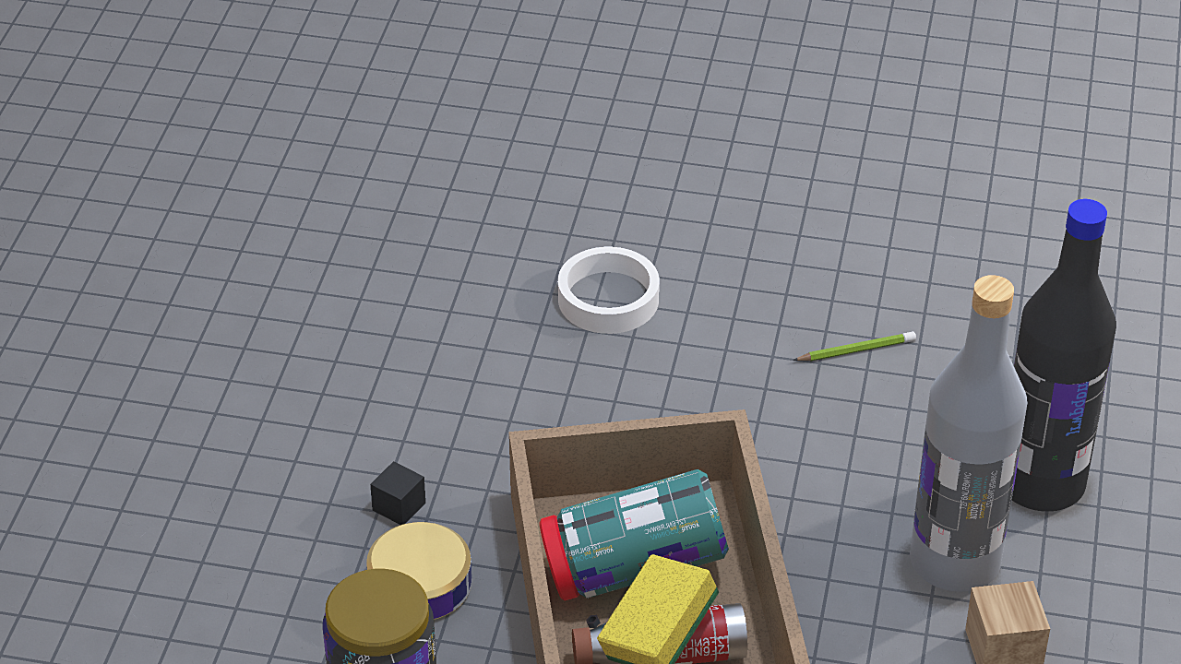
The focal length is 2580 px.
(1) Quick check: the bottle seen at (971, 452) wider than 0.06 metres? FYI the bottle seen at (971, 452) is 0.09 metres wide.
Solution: Yes
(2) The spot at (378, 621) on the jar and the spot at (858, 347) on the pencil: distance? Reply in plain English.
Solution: I get 0.73 metres.
